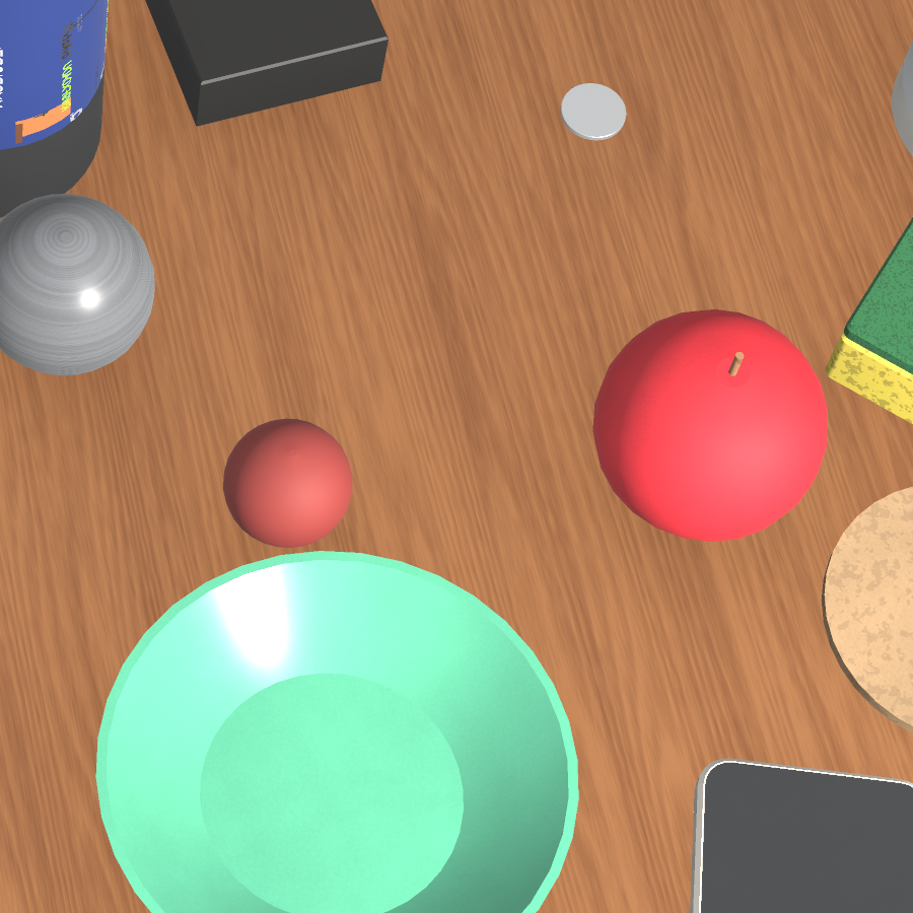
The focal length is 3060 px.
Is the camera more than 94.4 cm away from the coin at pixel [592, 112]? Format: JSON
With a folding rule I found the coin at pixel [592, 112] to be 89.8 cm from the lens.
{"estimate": false}
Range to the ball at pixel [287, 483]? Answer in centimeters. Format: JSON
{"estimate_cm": 79.6}
